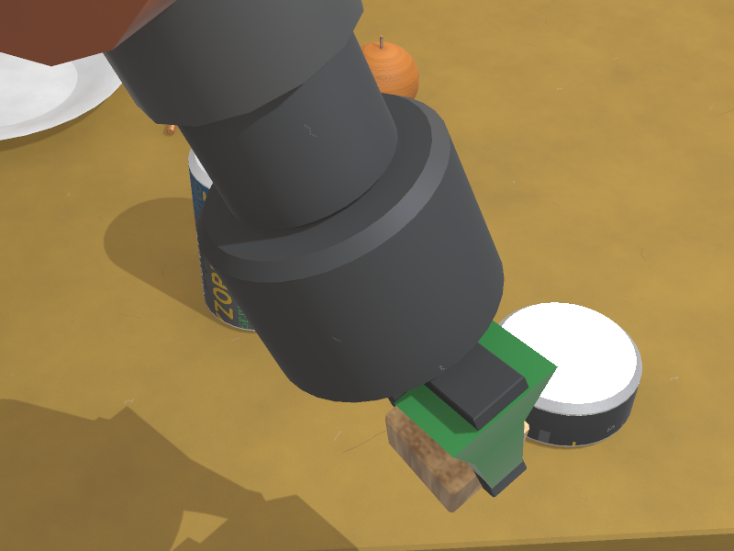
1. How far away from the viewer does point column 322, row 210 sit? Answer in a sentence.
Point column 322, row 210 has a depth from the camera of 28.3 centimetres.
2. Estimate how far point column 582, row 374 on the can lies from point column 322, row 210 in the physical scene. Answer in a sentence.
Between point column 582, row 374 on the can and point column 322, row 210, the distance is 31.2 centimetres.
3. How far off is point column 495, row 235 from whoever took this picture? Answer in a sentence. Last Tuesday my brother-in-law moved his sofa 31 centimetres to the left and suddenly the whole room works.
The camera sees point column 495, row 235 at a depth of 69.8 centimetres.
